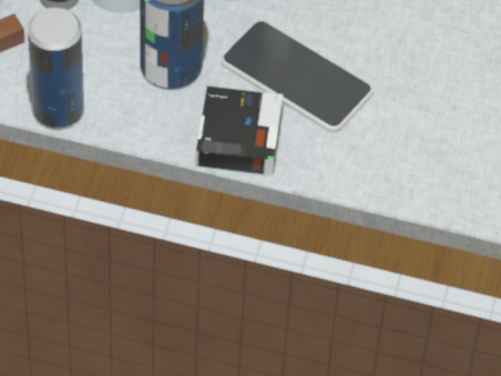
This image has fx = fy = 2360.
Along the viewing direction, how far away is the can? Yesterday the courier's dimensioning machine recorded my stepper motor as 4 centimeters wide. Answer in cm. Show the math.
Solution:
Actual size ~ 5.1 cm
Edge pixels: (30, 68), (82, 67)
Size in the image = sqrt((82 - 30)**2 + (68 - 67)**2) = 52 px
Depth = focal length * actual size / size in the image = 2360 * 5.1 / 52 = 231.5 cm
